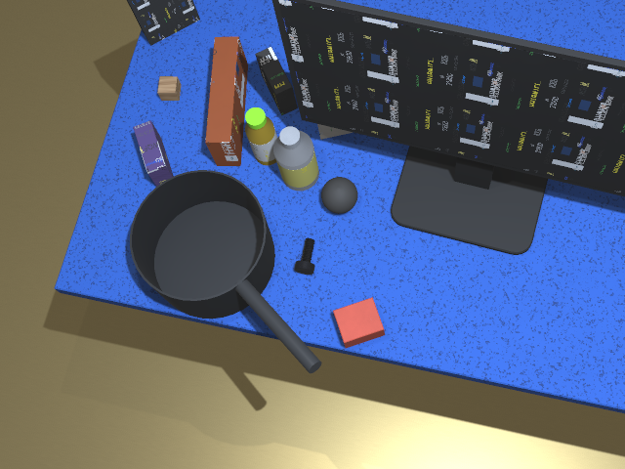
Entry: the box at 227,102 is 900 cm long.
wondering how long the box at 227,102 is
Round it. 900 cm can't be right. It looks like about 20 cm.
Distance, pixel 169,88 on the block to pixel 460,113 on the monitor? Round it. Roughly 54 cm
